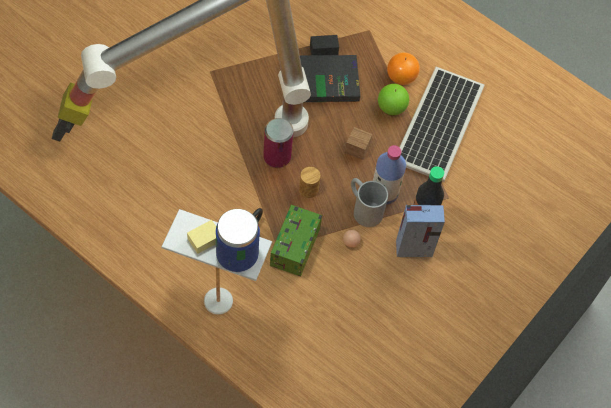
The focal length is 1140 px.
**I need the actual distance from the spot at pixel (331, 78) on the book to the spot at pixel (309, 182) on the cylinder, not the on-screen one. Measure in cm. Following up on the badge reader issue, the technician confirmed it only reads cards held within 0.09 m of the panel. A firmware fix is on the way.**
About 33cm, straight-line.

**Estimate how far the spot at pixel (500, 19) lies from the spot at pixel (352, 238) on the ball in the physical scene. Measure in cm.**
About 181cm.

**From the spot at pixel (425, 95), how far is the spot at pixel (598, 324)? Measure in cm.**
I get 117cm.

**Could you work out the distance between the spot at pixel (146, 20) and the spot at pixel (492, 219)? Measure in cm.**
100cm

